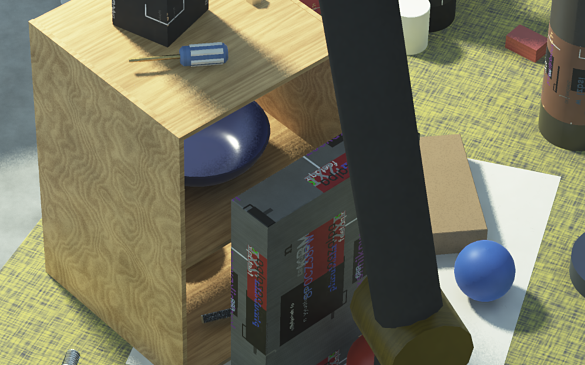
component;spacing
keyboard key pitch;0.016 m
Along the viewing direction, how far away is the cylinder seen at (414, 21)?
2.96 m.
